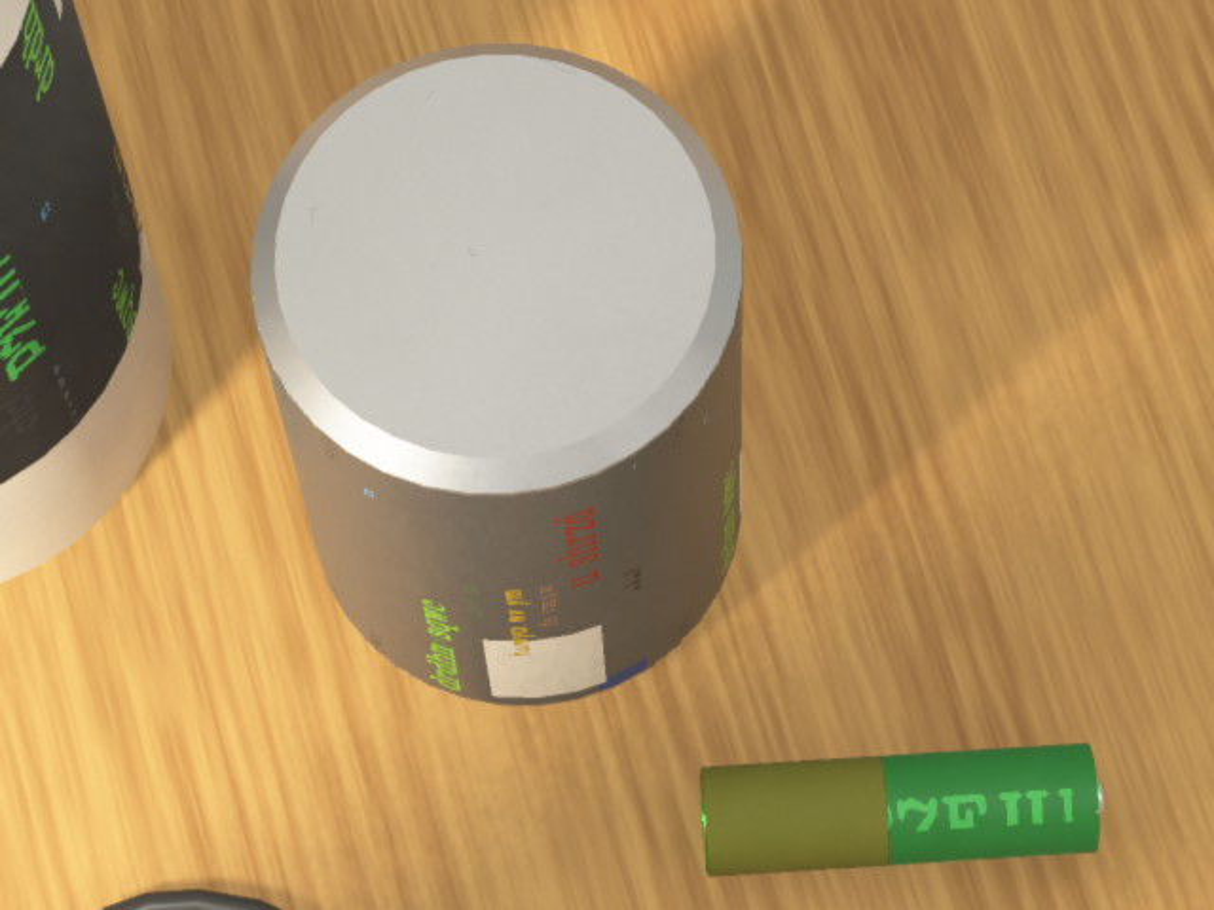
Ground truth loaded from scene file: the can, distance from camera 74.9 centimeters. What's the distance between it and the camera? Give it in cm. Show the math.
Depth = 74.9 cm (from the question)
Answer: 74.9 cm
